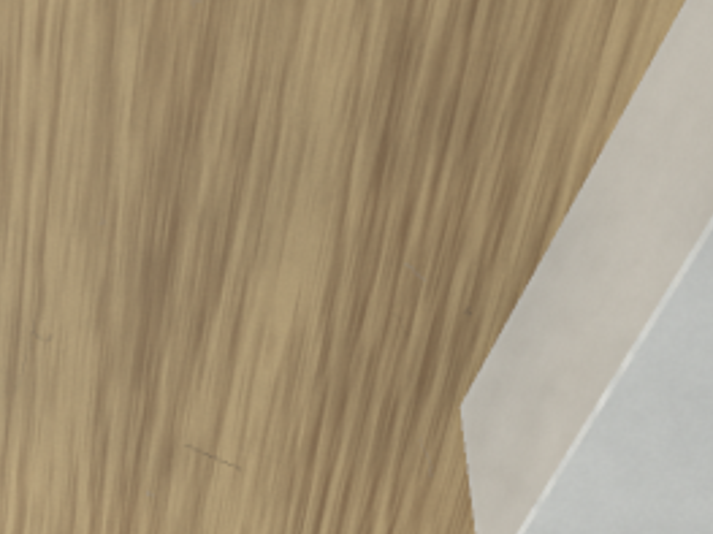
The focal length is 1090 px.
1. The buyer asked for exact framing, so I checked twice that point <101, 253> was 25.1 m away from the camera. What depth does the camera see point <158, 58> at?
23.6 centimeters
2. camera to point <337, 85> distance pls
23.7 centimeters
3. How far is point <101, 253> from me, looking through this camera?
Roughly 25.1 centimeters. The 25.1 m figure must have the wrong number or unit.
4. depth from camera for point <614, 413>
17.7 centimeters
